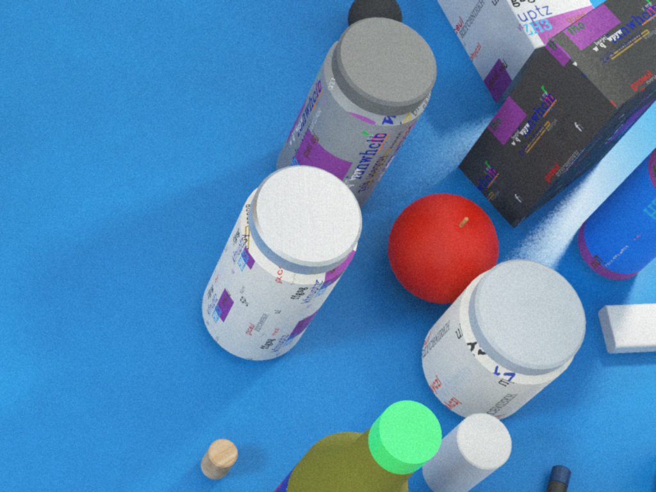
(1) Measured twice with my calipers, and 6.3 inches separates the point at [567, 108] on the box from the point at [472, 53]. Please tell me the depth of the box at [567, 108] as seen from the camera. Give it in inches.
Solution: 30
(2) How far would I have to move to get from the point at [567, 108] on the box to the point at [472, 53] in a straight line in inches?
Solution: 6.3
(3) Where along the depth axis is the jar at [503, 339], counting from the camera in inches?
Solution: 28.4
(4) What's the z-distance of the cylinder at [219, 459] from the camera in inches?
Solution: 28.2
